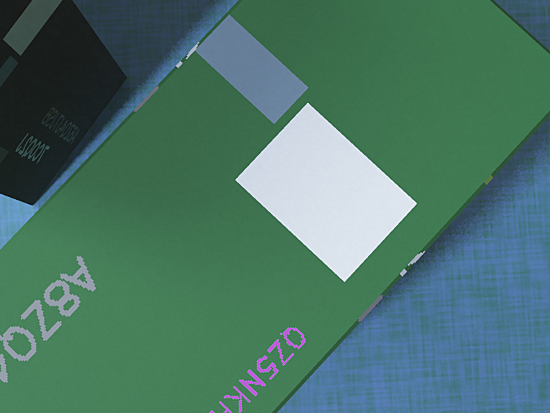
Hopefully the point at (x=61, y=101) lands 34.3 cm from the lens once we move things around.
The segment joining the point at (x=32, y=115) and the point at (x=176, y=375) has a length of 16.8 cm.
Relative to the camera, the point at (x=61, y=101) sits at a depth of 38.5 cm.
